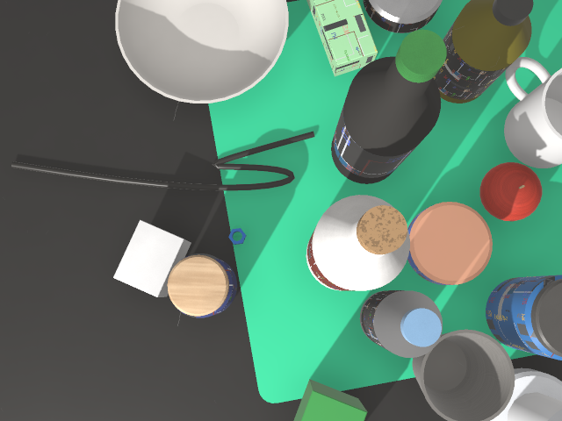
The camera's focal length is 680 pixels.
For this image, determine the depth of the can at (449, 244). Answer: around 68.4 cm
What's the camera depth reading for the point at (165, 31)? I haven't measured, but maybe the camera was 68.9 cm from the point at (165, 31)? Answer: around 74.4 cm
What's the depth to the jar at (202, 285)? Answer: around 62.1 cm
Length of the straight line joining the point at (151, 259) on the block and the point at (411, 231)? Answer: around 26.3 cm
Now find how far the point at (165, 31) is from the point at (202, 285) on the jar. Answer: around 29.9 cm
